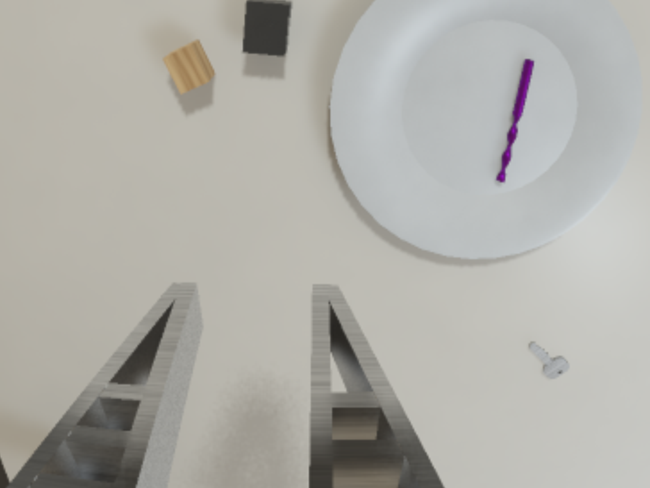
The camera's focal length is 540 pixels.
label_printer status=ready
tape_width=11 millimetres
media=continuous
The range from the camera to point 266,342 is 407 millimetres.
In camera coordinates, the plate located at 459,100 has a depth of 301 millimetres.
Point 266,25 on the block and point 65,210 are 194 millimetres apart.
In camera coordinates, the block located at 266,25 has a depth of 267 millimetres.
